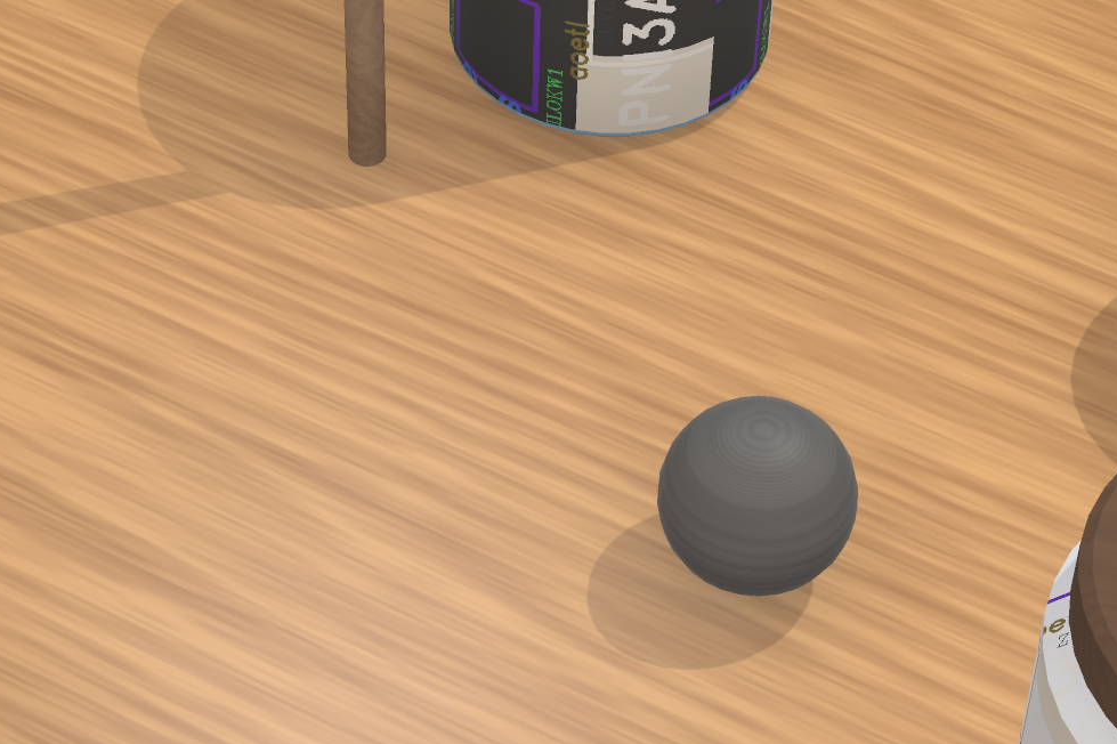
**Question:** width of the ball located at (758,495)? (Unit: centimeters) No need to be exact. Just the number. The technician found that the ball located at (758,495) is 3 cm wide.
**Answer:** 3

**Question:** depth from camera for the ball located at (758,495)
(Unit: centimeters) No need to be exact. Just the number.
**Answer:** 53

